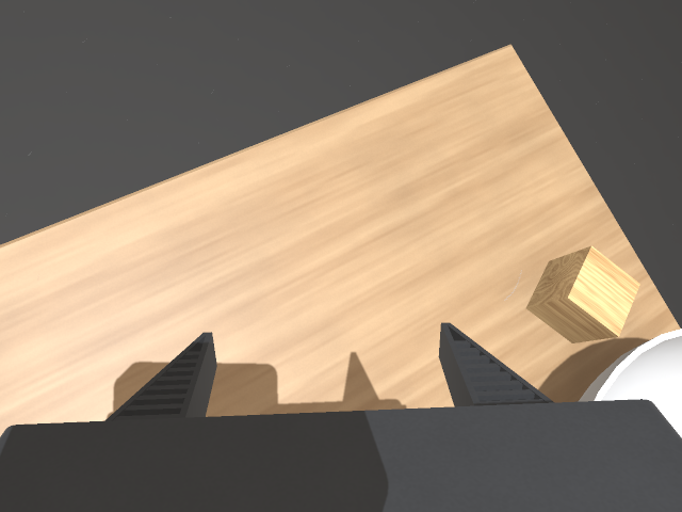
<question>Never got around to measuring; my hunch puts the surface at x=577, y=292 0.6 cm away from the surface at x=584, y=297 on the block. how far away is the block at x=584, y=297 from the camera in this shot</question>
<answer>about 28 cm</answer>
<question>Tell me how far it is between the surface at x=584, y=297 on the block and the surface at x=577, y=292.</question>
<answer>about 0.5 cm</answer>
